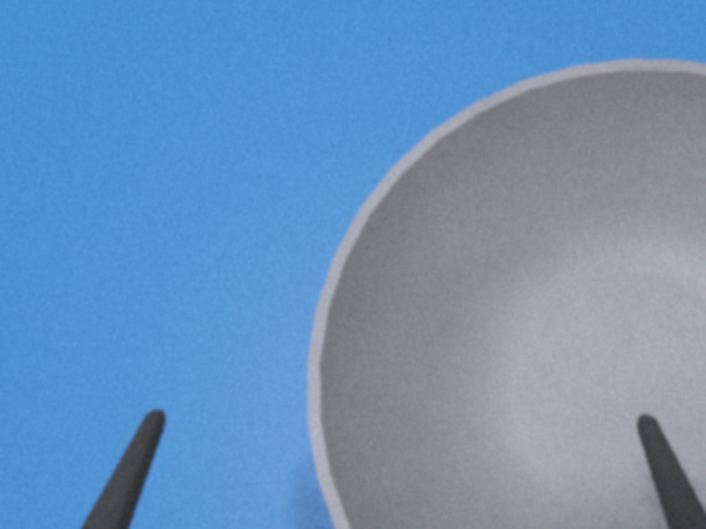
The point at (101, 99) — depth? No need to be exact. 27 cm.
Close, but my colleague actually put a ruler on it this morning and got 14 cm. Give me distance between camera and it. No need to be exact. 14 cm.
